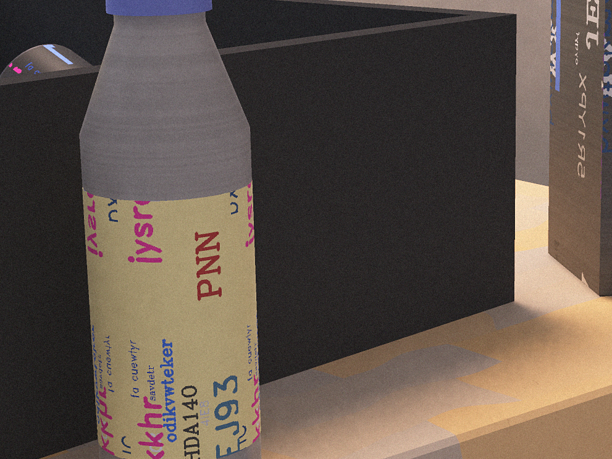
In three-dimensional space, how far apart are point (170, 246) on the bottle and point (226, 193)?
22 millimeters
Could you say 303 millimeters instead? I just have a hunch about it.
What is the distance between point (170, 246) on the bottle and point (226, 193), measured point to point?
22 millimeters
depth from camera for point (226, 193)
430 millimeters
